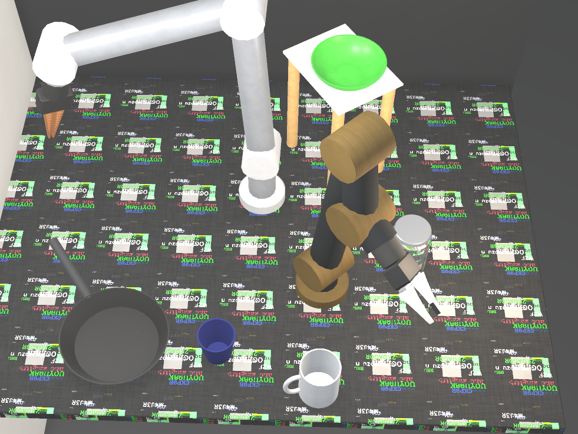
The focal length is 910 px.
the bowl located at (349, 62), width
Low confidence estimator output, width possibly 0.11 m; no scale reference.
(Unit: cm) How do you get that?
Distance from the camera: about 202.3 cm
Opposite edges: (311, 62), (386, 62)
Span in the image = 386 - 311 = 75 px
Actual span = distance from the camera * span in the image / focal length = 202.3 * 75 / 910 = 16.7 cm
